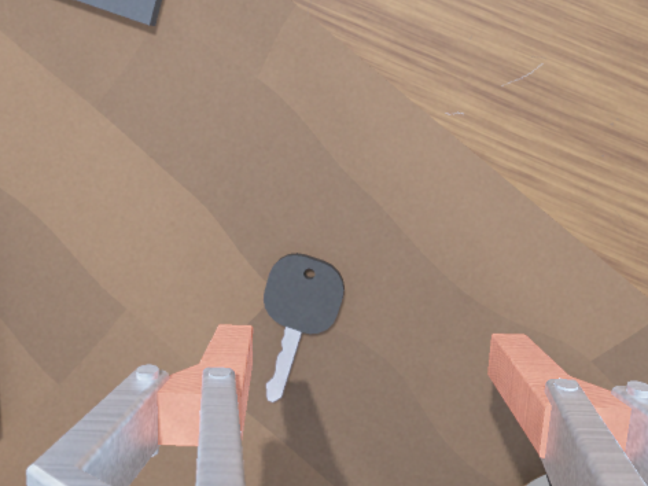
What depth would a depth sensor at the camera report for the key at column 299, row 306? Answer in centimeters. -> 23.1 cm.
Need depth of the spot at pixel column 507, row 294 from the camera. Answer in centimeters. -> 22.2 cm.
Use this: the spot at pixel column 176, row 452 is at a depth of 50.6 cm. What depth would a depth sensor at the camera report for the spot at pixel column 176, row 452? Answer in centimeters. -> 50.6 cm.
